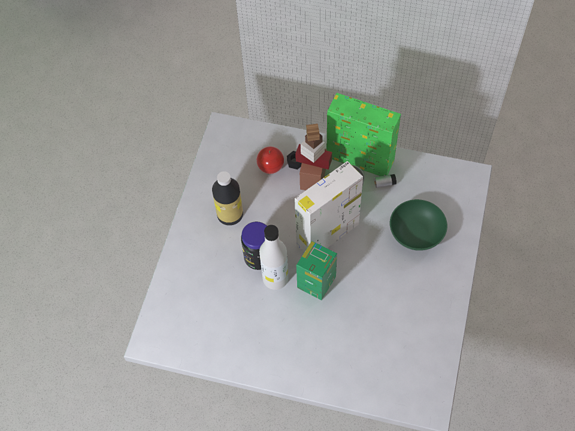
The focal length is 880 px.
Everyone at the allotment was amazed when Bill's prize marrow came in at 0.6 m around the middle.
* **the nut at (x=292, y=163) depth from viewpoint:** 2.2 m
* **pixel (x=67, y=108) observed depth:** 3.3 m
